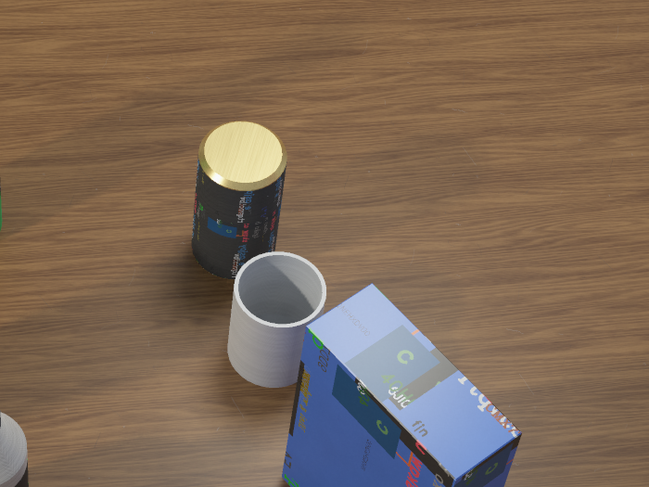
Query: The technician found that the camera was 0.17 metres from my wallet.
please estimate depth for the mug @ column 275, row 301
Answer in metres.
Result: 1.57 metres
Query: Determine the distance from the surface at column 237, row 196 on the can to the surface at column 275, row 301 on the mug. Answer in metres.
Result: 0.1 metres
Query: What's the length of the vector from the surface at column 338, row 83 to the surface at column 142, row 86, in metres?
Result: 0.17 metres
